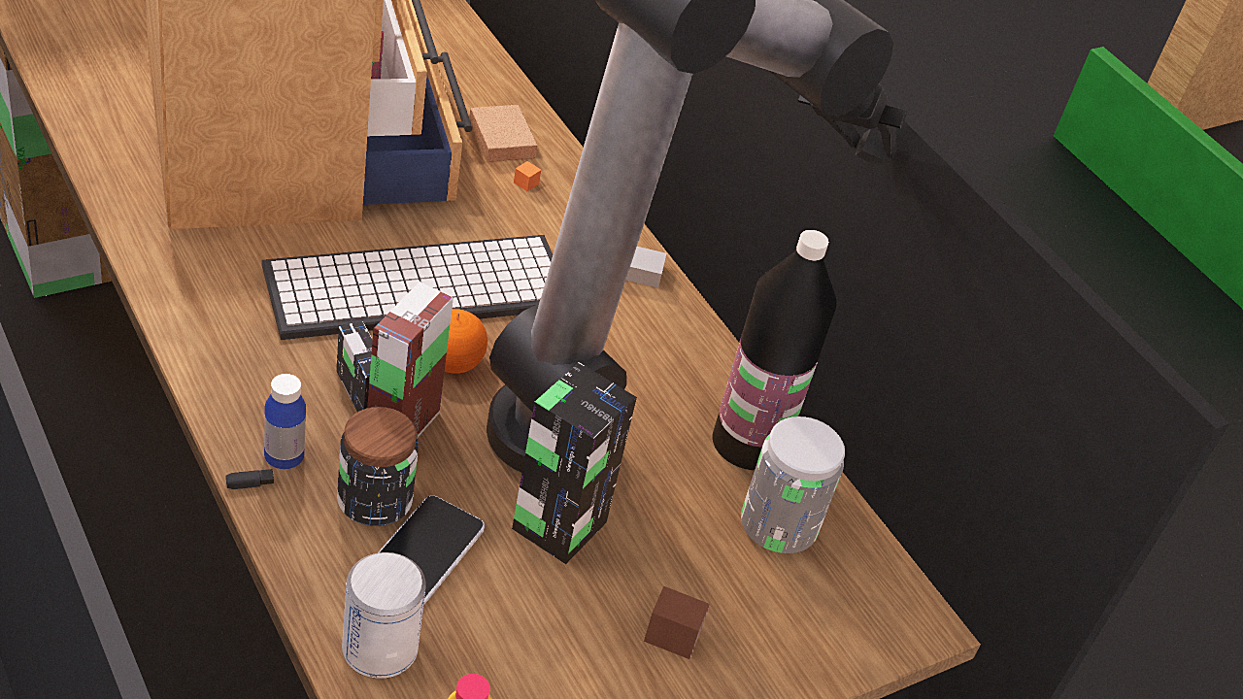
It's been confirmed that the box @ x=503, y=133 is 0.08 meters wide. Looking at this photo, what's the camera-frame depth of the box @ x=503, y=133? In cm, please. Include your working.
Physical size ≈ 8.0 cm (as stated)
Edge pixels: (476, 134), (529, 130)
Apparent size = √((529 - 476)² + (134 - 130)²) = 53 px
Focal length ≈ 1600 px
Distance from the camera = focal length × physical size / apparent size = 1600 × 8.0 / 53 = 241.5 cm
